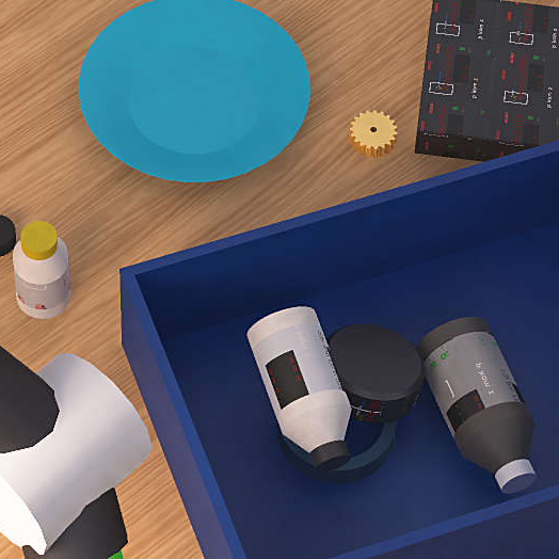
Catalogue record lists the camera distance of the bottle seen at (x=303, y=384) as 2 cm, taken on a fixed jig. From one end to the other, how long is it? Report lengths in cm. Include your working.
2 cm can't be right, so I'll go by the picture.
Depth ≈ 200.4 cm
Edges: (276, 312), (335, 469)
Span in pixels = √((335 − 276)² + (469 − 312)²) = 168 px
Focal length ≈ 2570 px
True span = depth × span in pixels / focal length = 200.4 × 168 / 2570 = 13.1 cm
